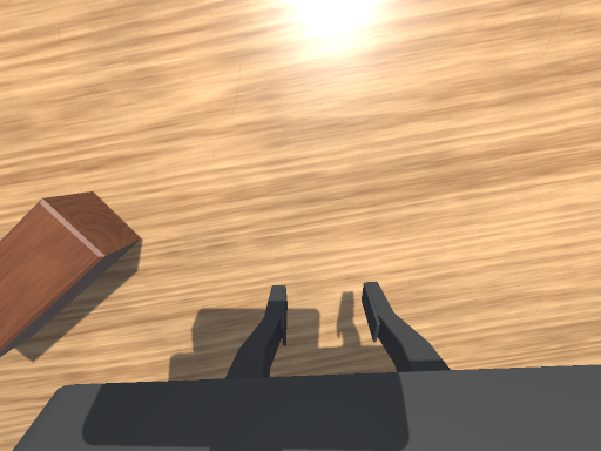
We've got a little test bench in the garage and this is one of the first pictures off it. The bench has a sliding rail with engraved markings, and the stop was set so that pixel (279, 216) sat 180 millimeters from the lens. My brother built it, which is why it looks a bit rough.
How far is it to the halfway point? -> 90 millimeters
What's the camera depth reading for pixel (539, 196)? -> about 180 millimeters
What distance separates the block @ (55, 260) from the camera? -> about 144 millimeters
